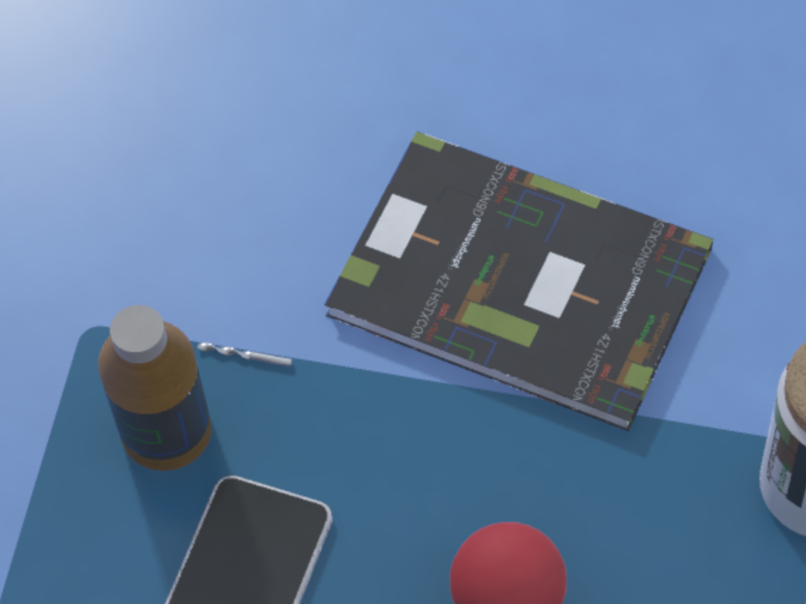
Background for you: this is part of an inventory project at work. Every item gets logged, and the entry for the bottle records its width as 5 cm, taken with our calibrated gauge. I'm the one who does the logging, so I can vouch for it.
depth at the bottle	131 cm
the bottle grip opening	5 cm
